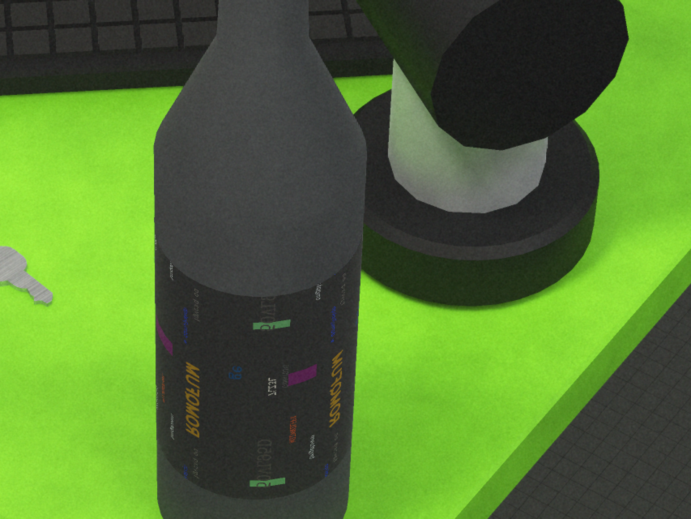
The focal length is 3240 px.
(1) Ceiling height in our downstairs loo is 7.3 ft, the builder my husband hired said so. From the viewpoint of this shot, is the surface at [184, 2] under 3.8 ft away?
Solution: No.
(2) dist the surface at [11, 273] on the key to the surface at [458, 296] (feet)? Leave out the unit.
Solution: 0.6
